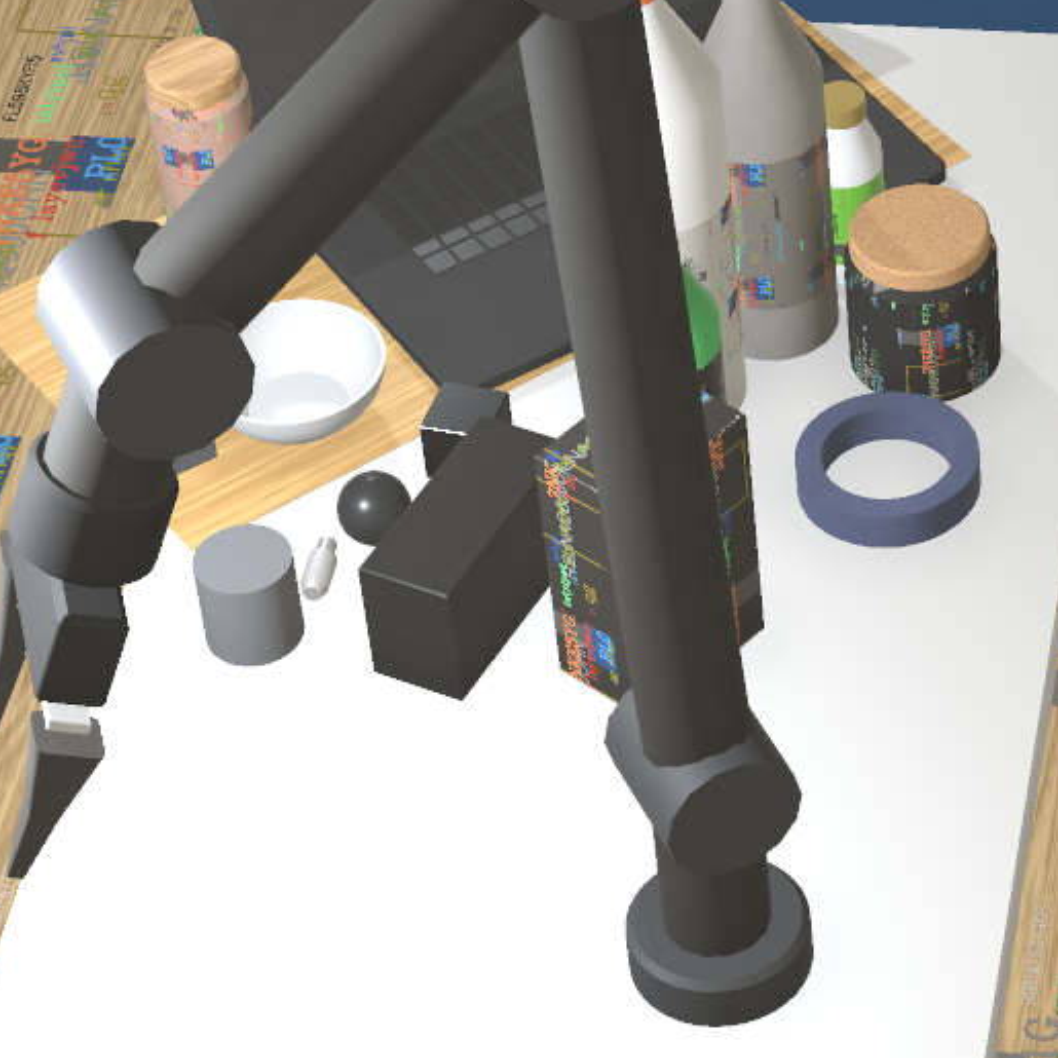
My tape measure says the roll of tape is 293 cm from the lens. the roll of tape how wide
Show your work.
Depth = 293.0 cm, as given
Edge pixels: (796, 470), (978, 470)
Size in pixels = 978 - 796 = 182 px
Focal length ~ 5150 px
Real size = depth * size in pixels / focal length = 293.0 * 182 / 5150 = 10.4 cm
